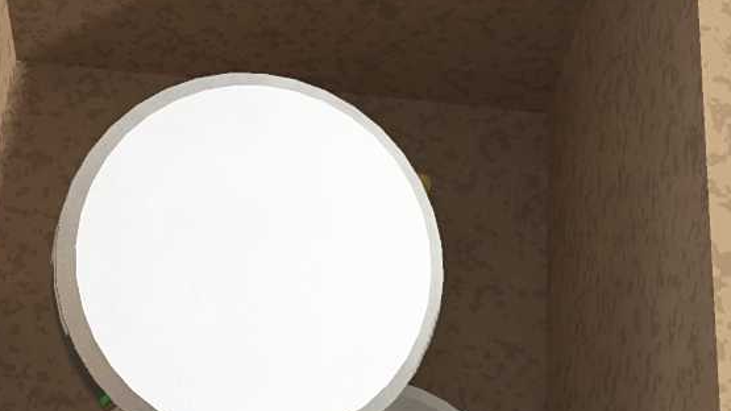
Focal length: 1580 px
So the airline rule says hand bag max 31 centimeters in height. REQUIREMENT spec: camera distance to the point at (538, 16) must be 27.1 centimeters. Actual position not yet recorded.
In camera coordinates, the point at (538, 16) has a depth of 48.5 centimeters.
